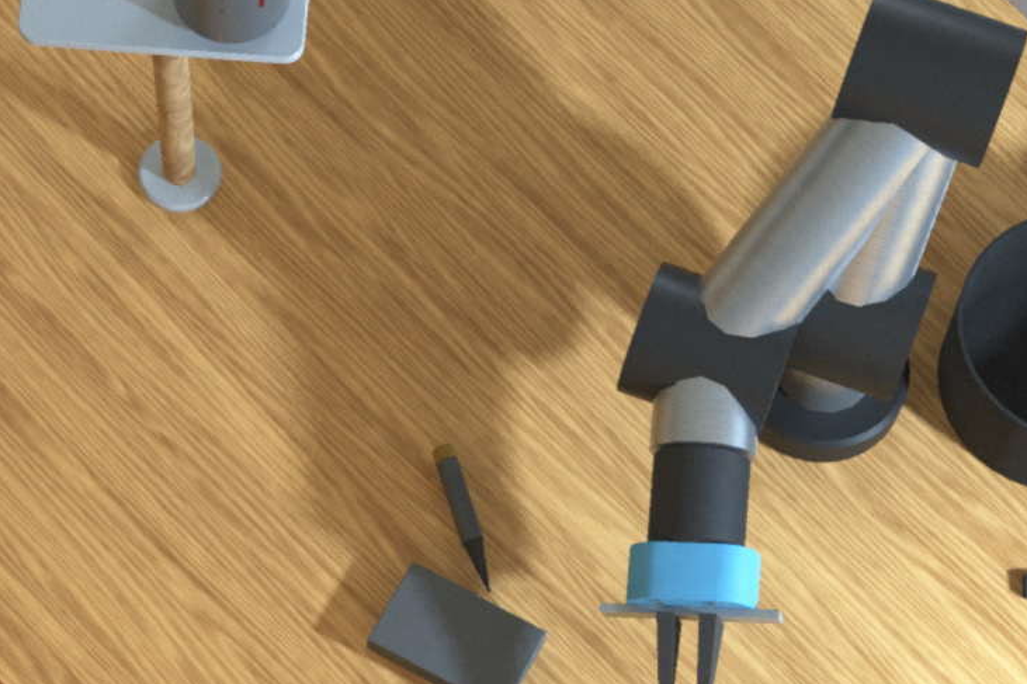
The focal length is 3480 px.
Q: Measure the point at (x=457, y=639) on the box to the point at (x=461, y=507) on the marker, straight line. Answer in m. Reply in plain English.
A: 0.1 metres or so.
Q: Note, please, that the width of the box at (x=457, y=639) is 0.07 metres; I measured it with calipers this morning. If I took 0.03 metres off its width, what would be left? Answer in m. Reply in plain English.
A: It works out to 0.04 metres.
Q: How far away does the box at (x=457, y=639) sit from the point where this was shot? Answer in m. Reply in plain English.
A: That's 2.41 metres.
